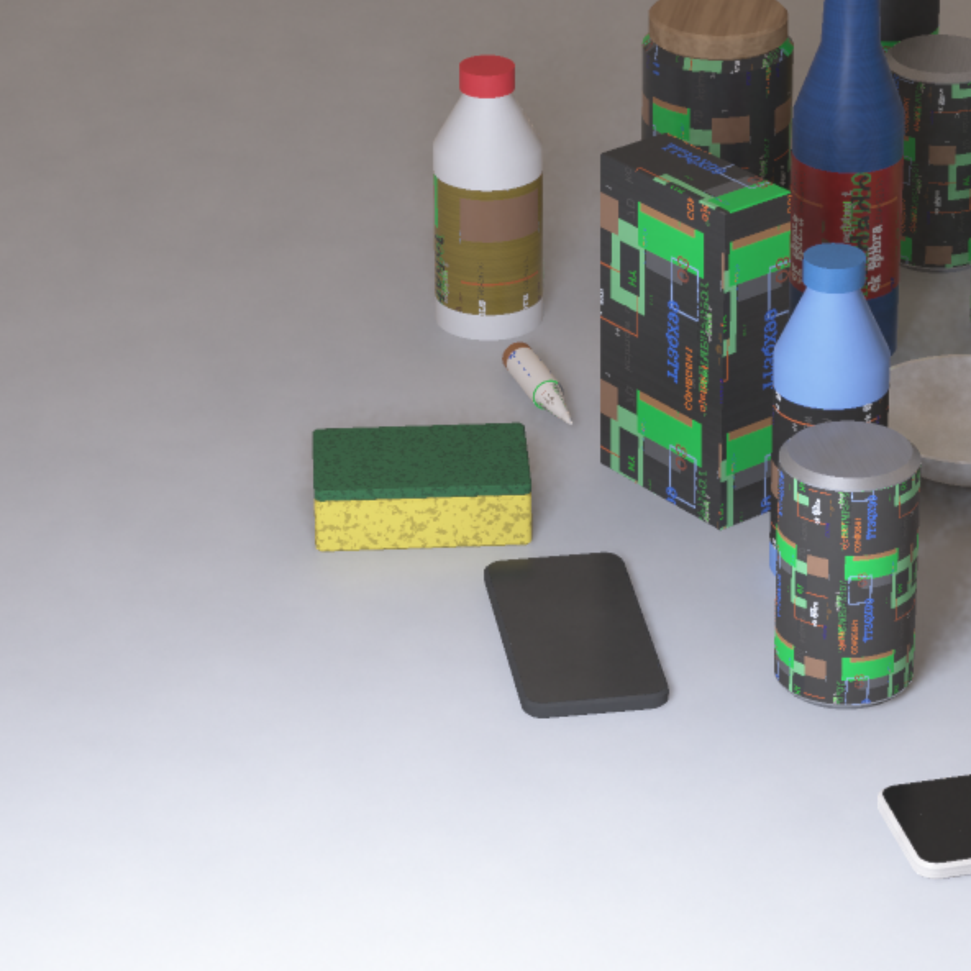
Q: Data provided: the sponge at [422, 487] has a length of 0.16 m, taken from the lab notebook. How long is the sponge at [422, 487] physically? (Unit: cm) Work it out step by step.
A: Real size ≈ 16.0 cm (your figure)
So the length is 16.0 cm.
